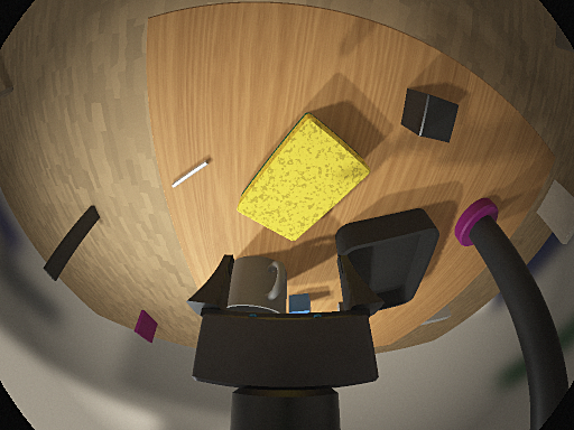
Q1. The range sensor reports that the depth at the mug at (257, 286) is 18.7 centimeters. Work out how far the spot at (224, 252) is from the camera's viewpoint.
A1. That's 21.4 centimeters.

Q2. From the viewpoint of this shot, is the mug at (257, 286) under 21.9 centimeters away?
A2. yes

